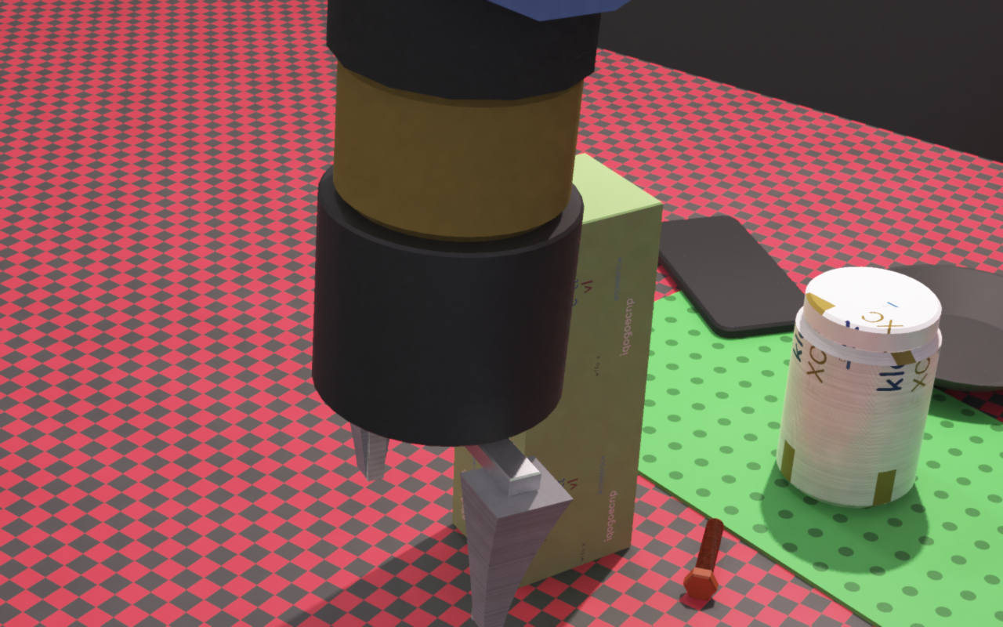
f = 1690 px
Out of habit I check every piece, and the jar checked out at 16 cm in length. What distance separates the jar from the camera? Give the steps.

Physical span ≈ 16.0 cm (your figure)
Opposite edges: (836, 506), (879, 269)
Apparent span = √((879 - 836)² + (506 - 269)²) = 241 px
Depth = focal length × physical span / apparent span = 1690 × 16.0 / 241 = 112.2 cm
